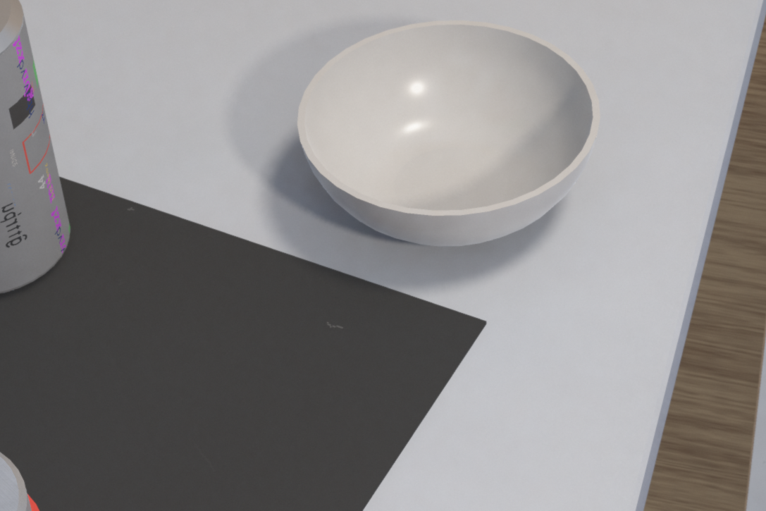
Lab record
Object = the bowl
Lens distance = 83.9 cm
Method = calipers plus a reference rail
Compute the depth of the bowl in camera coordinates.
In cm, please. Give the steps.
Distance from the camera = 83.9 cm (as stated)
There's nothing to calculate: the depth is 83.9 cm.
